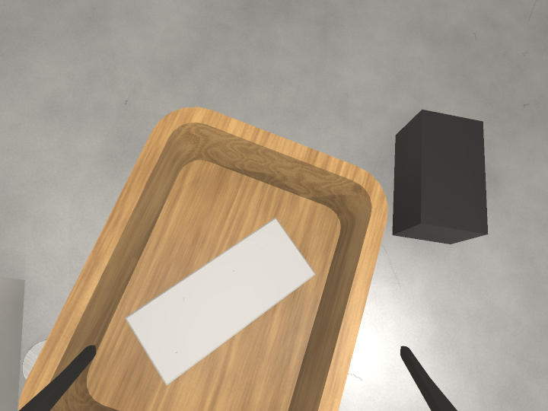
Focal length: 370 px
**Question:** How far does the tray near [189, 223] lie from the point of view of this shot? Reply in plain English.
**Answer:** About 198 millimetres from the camera.

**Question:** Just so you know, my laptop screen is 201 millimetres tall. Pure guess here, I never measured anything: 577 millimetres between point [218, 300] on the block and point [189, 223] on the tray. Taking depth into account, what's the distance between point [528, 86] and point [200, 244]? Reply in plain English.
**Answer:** roughly 255 millimetres

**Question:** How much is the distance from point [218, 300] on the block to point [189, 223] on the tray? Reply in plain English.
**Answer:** Roughly 54 millimetres.

